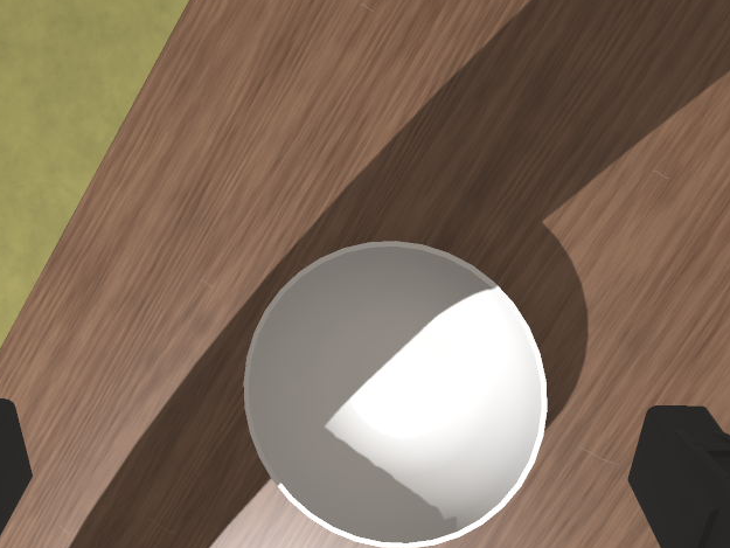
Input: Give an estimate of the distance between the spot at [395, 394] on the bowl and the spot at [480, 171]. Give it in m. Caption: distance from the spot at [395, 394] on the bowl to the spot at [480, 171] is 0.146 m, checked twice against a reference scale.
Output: It comes to 0.146 m.
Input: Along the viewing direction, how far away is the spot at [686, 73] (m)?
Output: That's 0.396 m.
